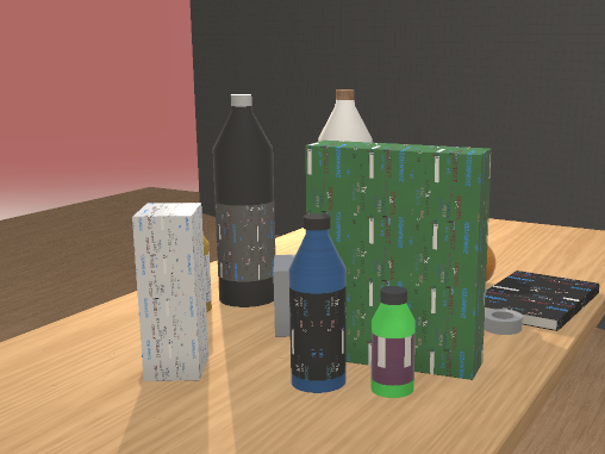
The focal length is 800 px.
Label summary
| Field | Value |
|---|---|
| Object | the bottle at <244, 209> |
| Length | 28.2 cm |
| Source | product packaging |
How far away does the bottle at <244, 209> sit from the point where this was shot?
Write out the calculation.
True size: about 28.2 cm (your figure)
Endpoints: (241, 94), (247, 306)
Size in the image = sqrt((247 - 241)^2 + (306 - 94)^2) = 212 px
Depth = focal length * true size / size in the image = 800 * 28.2 / 212 = 106.4 cm
